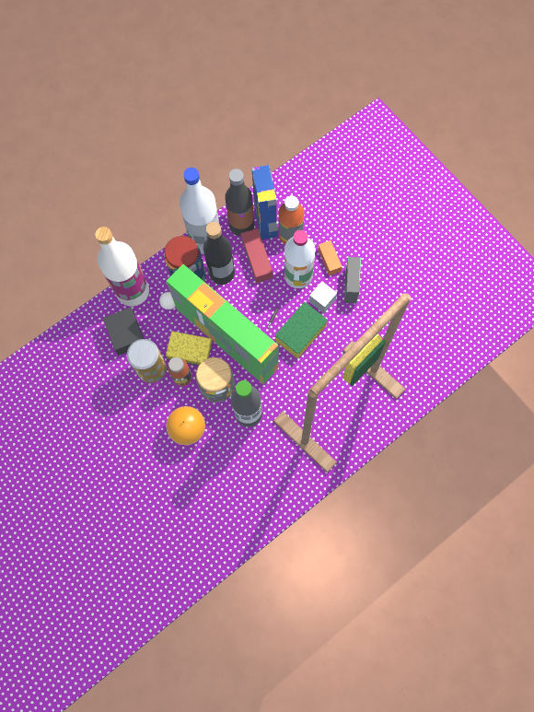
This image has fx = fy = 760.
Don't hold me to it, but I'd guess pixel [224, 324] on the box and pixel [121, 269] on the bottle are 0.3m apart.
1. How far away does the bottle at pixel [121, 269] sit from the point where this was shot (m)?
1.55
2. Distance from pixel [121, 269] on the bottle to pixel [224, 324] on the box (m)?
0.24
